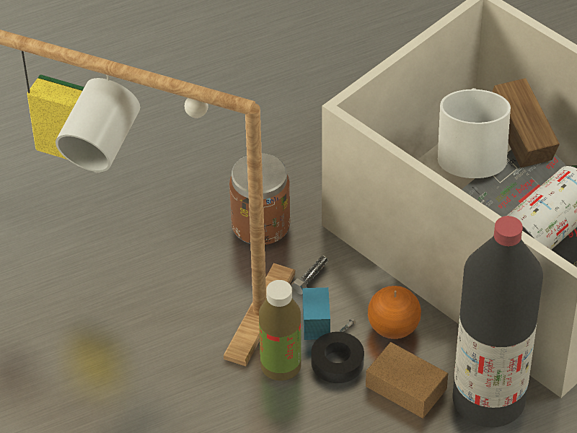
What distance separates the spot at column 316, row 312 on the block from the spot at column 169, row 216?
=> 0.3 meters.
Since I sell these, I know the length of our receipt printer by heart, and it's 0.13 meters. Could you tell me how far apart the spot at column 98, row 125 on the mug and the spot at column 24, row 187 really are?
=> 0.4 meters.
